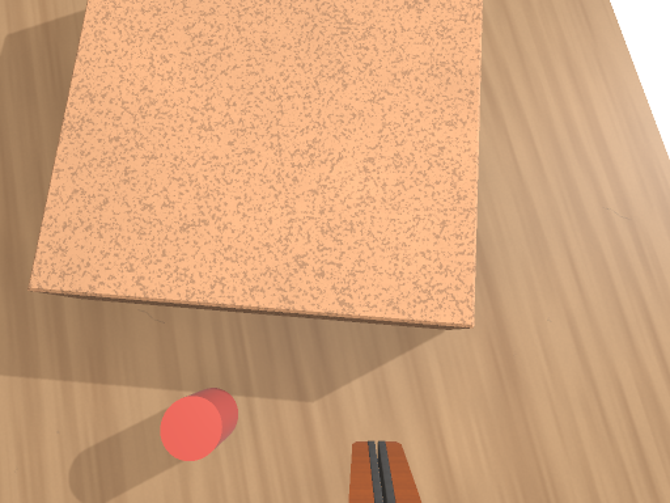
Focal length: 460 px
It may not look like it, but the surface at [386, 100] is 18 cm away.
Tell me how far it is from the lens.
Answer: 18 cm
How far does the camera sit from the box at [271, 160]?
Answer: 17.5 cm
